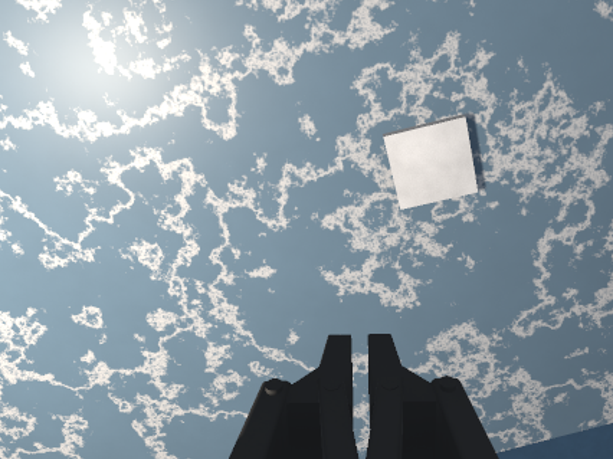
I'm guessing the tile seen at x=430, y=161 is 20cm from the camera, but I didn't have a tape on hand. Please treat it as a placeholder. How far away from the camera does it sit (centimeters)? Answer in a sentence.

I'd say 40.3 cm.

